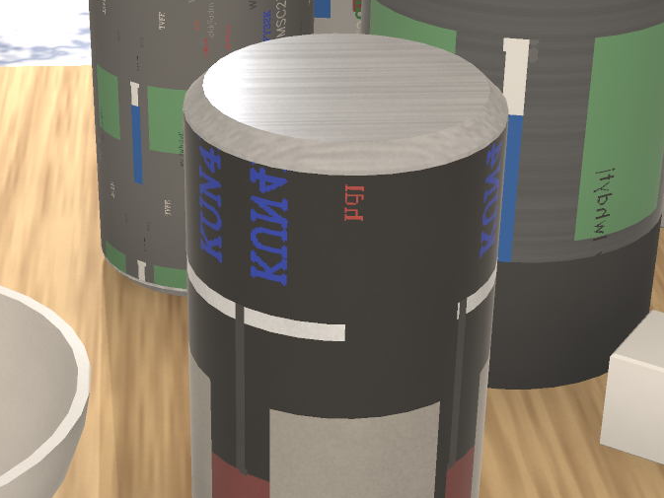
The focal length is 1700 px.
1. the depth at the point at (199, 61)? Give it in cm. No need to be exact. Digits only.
47
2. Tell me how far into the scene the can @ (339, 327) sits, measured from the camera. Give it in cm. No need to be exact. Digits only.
33
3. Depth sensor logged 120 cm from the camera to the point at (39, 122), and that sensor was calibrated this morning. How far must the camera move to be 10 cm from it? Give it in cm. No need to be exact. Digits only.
110
